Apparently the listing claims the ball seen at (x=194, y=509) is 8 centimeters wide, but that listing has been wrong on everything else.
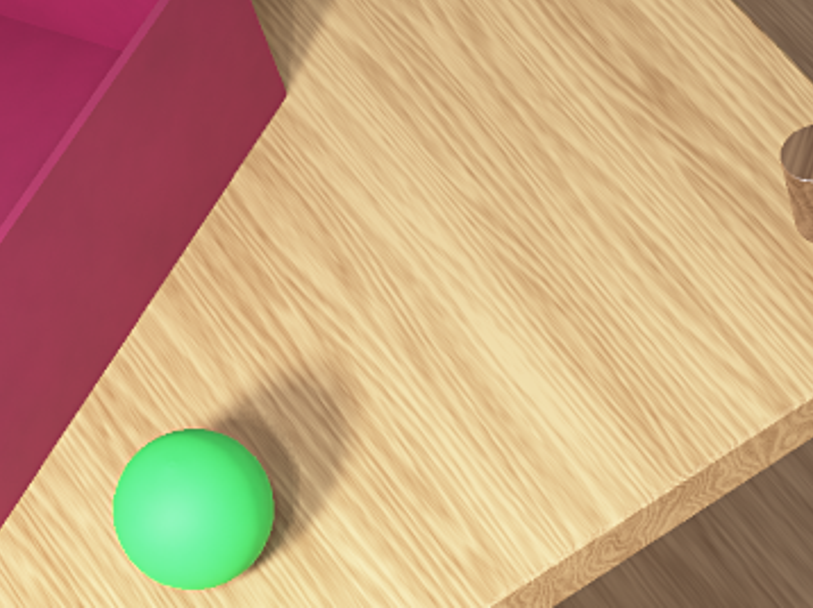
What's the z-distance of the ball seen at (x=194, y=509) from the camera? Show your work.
Actual span ≈ 6.4 cm
Endpoints: (114, 509), (271, 509)
Apparent span = 271 - 114 = 157 px
Focal length ≈ 3590 px
Depth = focal length * actual span / apparent span = 3590 * 6.4 / 157 = 146.3 cm
